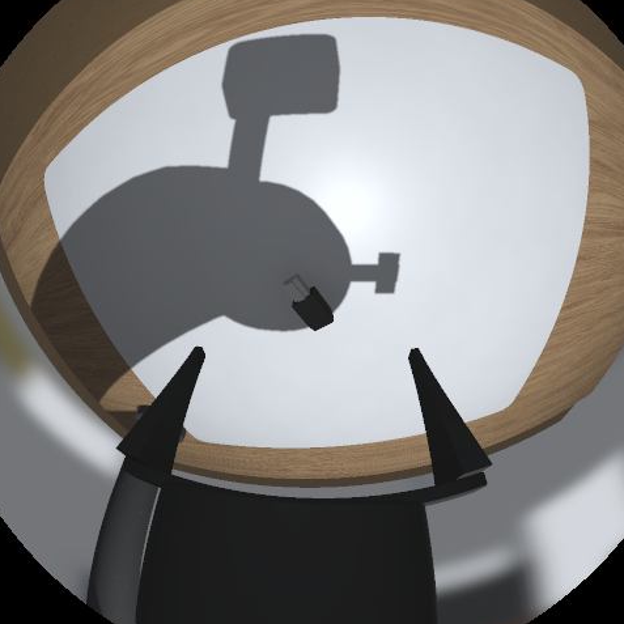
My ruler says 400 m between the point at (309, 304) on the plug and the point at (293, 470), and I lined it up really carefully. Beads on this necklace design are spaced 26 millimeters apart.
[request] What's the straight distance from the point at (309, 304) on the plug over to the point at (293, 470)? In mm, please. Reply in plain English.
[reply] 400 m can't be right. It looks like about 397 millimeters.
